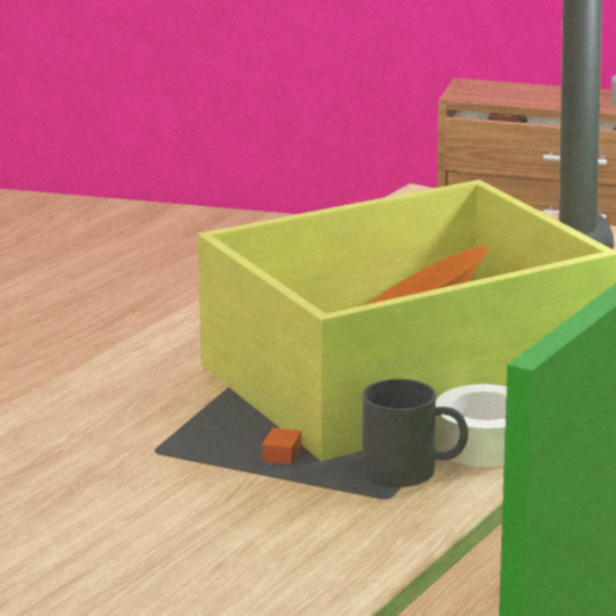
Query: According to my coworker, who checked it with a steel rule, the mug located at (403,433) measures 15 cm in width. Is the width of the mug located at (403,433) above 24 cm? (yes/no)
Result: no
